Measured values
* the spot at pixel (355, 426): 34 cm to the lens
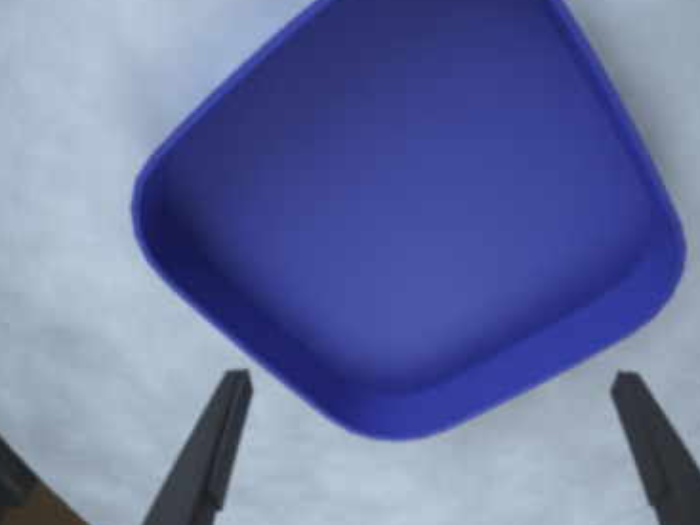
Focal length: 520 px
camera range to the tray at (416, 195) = 28.4 cm.
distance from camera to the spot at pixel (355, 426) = 34 cm.
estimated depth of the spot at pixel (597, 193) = 27.2 cm.
